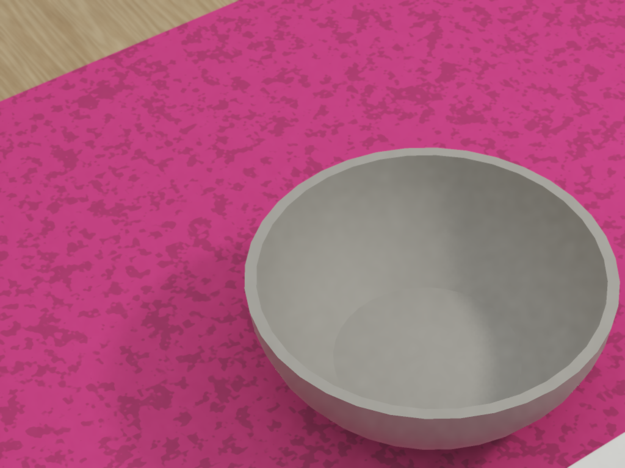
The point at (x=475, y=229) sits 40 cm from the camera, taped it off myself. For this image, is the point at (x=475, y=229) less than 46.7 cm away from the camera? Yes
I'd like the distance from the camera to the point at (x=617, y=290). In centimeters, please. 36.5
